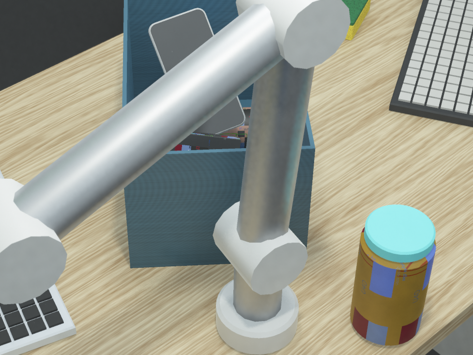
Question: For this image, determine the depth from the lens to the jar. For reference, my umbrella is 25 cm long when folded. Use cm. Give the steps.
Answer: Physical size: about 7.3 cm
Opposite edges: (356, 269), (429, 280)
Apparent size = sqrt((429 - 356)^2 + (280 - 269)^2) = 74 px
Focal length: about 1020 px
Distance = focal length * physical size / apparent size = 1020 * 7.3 / 74 = 100.6 cm
